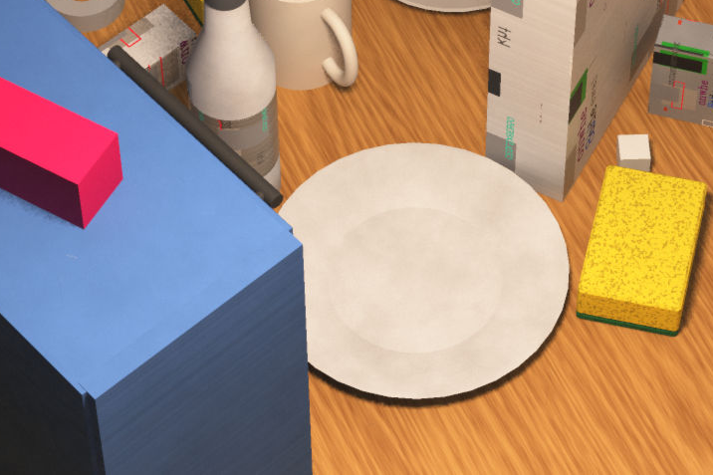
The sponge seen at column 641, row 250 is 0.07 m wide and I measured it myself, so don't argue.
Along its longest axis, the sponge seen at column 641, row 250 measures 0.11 m.
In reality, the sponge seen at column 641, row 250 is 0.07 m wide.
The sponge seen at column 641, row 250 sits 2.13 m from the camera.
